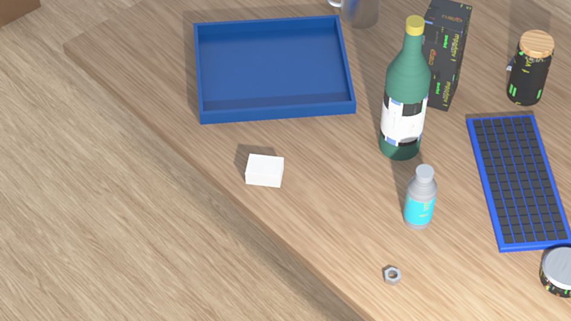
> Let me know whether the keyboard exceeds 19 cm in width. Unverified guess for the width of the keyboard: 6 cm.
No.
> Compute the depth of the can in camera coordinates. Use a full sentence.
The can sits 161 cm from the camera.
